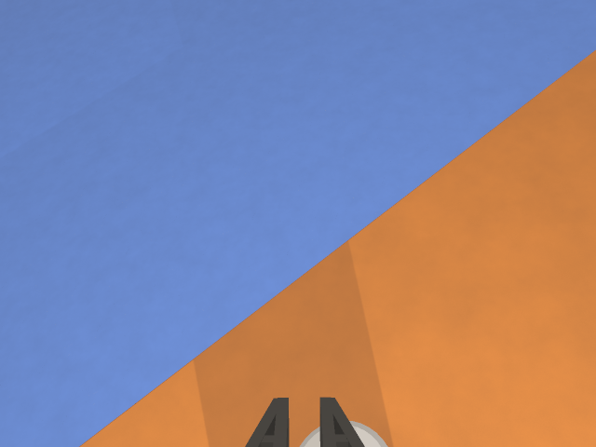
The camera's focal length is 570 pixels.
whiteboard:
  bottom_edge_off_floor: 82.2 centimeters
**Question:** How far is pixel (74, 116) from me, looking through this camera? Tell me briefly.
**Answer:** I'd estimate 203.3 centimeters.

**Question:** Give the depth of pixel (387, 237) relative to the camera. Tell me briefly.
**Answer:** It's about 59.5 centimeters away.

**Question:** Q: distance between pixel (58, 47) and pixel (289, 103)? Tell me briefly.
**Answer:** Estimated: 113.9 centimeters.

